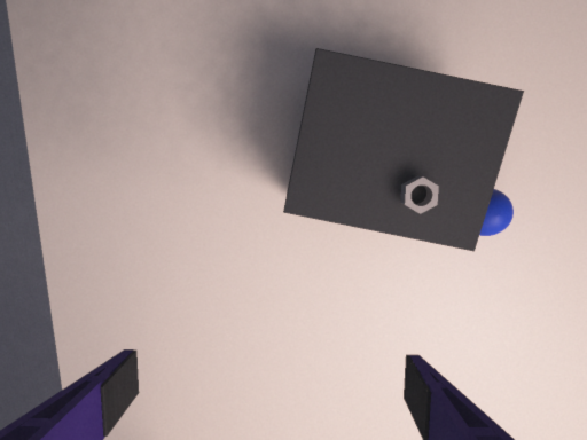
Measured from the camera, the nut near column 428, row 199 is 8.4 inches away.
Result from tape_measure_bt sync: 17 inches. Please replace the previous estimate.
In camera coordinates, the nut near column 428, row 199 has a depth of 17 inches.
